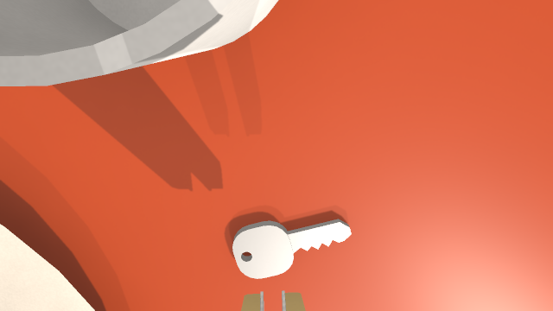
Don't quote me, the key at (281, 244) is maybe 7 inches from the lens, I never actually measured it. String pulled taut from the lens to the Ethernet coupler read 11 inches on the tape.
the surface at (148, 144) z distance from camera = 5 inches
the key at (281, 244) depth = 5 inches
